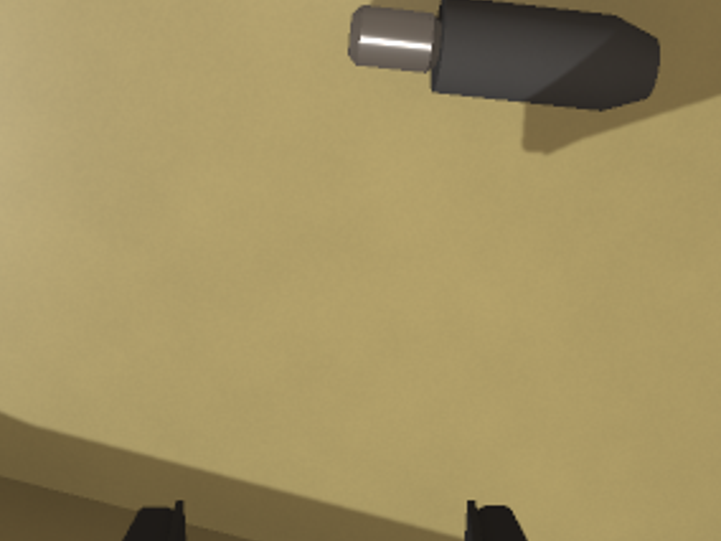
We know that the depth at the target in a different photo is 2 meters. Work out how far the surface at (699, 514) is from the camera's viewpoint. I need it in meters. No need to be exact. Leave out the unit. 0.24
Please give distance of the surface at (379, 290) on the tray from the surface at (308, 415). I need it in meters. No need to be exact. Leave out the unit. 0.03
